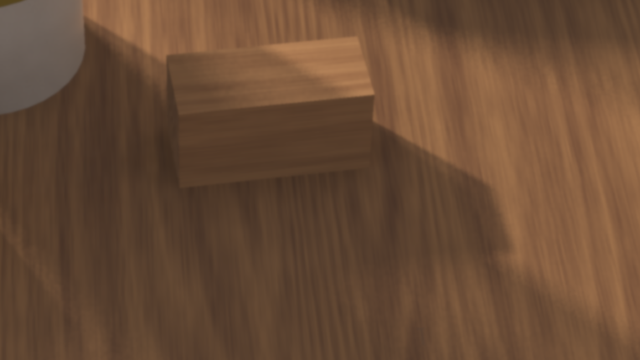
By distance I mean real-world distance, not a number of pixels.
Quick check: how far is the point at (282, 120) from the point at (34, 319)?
about 88 mm

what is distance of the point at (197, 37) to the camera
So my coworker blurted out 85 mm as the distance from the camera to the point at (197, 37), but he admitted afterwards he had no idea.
about 687 mm

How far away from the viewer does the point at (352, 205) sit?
about 639 mm

